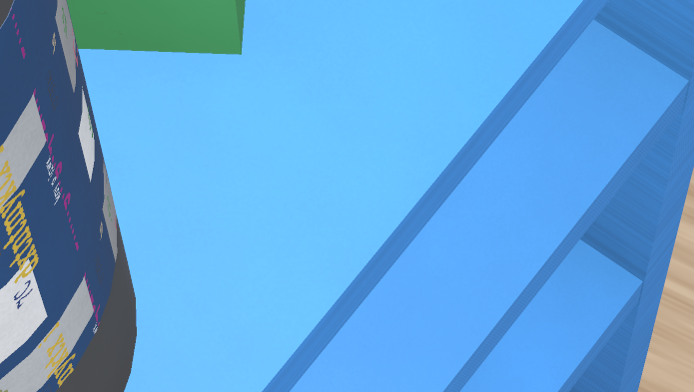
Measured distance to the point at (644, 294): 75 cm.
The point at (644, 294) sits 75 cm from the camera.
